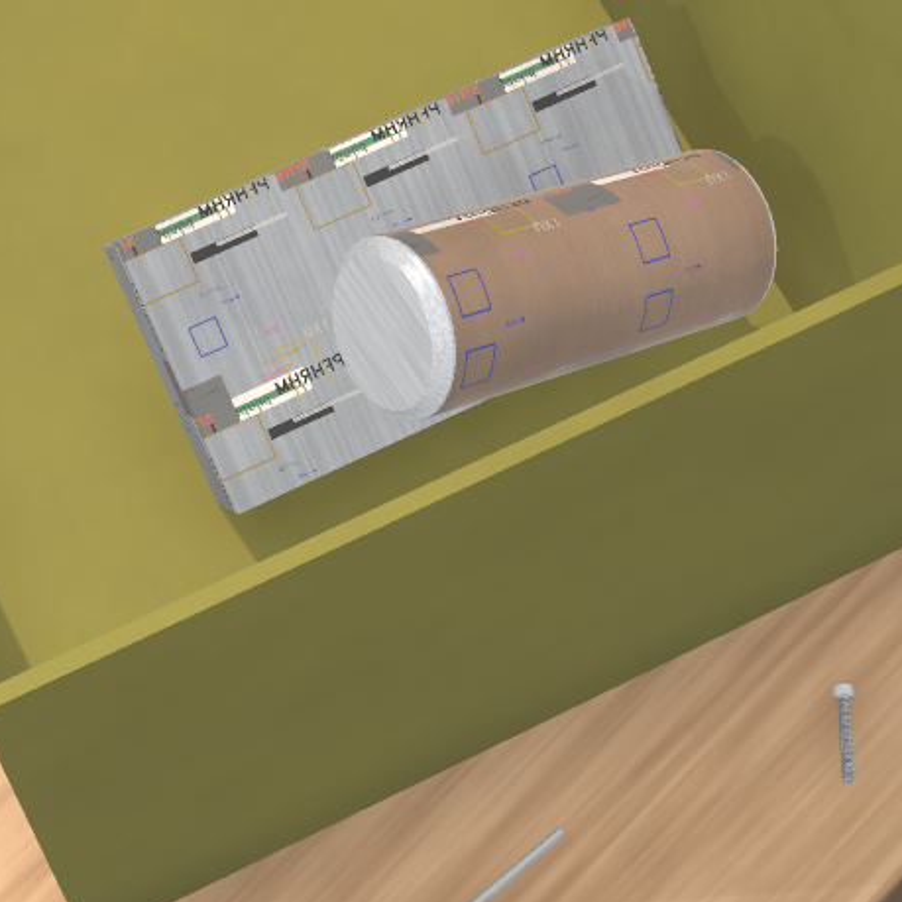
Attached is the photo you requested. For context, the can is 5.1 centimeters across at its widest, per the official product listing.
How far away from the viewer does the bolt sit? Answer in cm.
It's 80.3 centimeters away.
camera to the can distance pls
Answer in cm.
72.6 centimeters from the camera.
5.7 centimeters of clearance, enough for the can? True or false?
True
